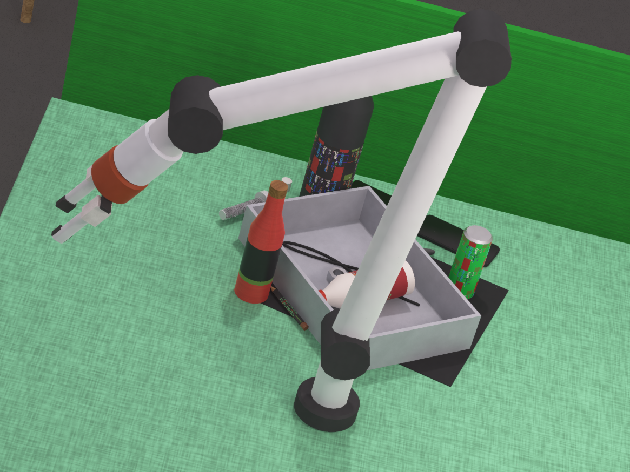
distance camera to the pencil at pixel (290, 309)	3.52 metres.
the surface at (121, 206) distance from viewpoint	3.67 metres.
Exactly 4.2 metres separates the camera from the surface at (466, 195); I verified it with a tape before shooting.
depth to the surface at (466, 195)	4.2 metres.
